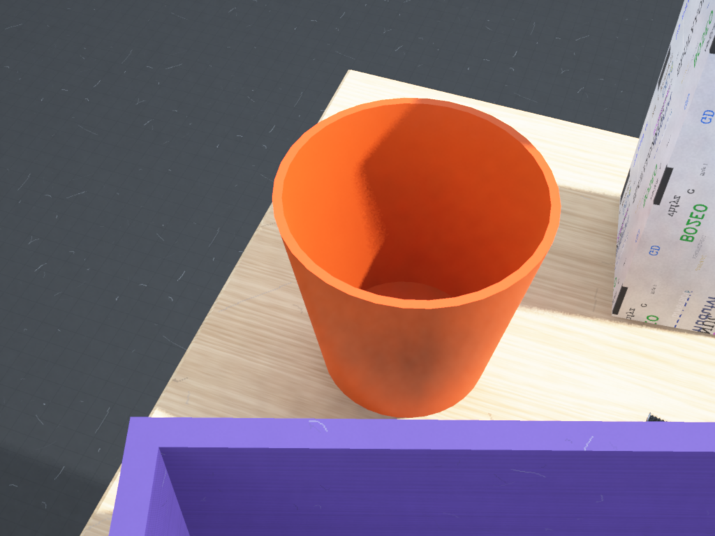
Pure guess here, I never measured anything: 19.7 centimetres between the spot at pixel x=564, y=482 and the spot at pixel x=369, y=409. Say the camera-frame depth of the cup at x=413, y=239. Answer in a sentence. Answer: The camera sees the cup at x=413, y=239 at a depth of 35.7 centimetres.
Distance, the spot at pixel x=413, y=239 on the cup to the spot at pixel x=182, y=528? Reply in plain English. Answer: Straight-line distance, the spot at pixel x=413, y=239 on the cup to the spot at pixel x=182, y=528: 14 centimetres.
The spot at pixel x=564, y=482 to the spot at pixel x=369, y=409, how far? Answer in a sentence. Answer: The Euclidean distance from the spot at pixel x=564, y=482 to the spot at pixel x=369, y=409 measures 9.5 centimetres.
